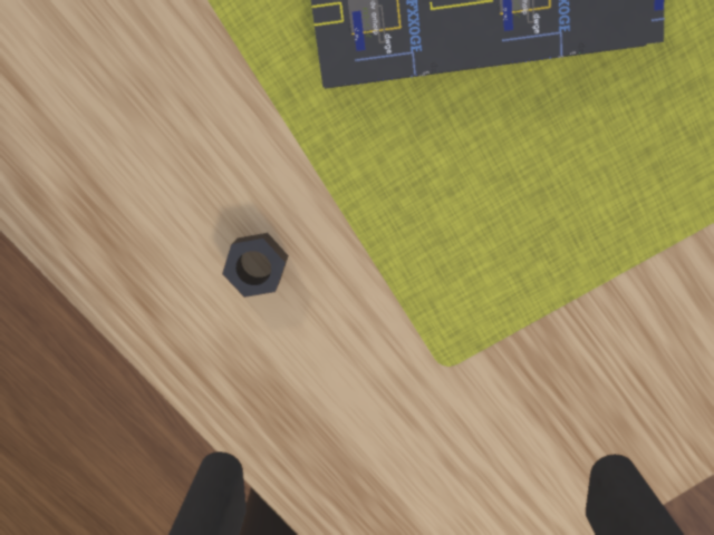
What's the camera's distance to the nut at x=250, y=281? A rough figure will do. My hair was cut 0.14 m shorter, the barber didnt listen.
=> 0.39 m
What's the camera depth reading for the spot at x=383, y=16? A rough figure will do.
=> 0.34 m
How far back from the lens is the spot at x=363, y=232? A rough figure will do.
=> 0.4 m
